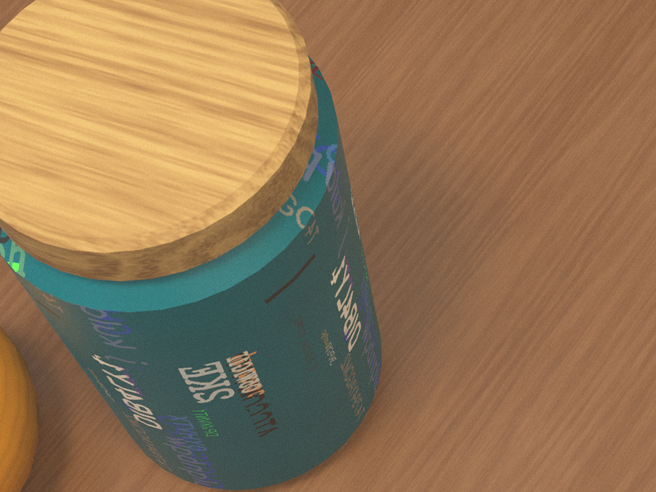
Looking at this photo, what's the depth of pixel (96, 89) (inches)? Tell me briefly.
Looks like 9.4 in.
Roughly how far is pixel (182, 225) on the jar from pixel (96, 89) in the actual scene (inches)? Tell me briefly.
Estimated: 1.5 in.
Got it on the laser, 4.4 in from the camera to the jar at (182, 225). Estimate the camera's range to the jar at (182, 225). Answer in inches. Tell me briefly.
Depth: 4.4 in.
